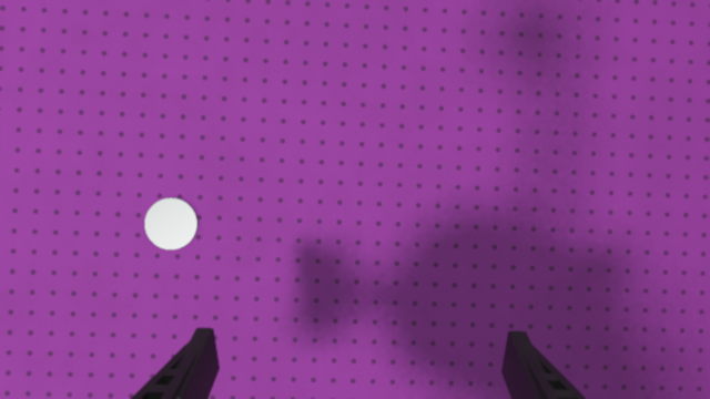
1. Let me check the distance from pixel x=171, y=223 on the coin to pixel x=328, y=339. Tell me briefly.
About 9.8 cm.
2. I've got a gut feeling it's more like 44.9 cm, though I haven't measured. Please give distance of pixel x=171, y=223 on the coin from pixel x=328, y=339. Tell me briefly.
It's about 9.8 cm.
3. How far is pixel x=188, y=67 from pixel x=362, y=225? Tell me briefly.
~11.9 cm
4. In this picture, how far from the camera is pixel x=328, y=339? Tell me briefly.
Roughly 22.8 cm.
